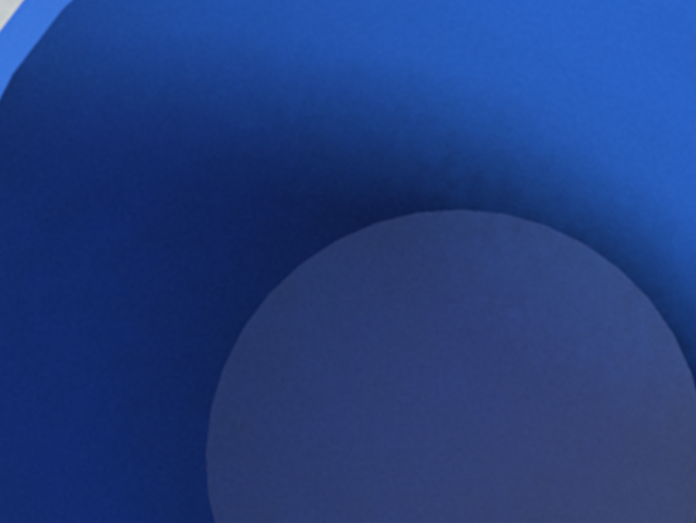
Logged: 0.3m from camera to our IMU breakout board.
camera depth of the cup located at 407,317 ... 0.389m
